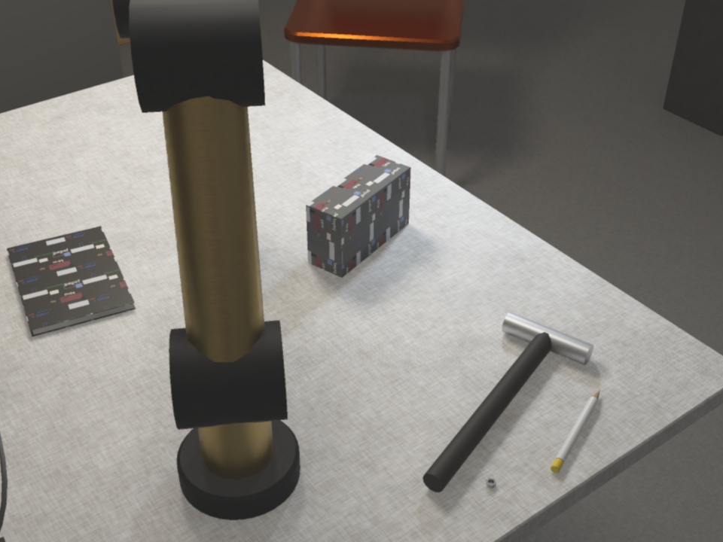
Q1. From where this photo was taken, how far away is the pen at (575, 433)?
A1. The pen at (575, 433) sits about 1063 millimetres away.

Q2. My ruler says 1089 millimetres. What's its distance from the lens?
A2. It's 1089 millimetres away.

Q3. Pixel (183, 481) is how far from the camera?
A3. Depth: 1006 millimetres.

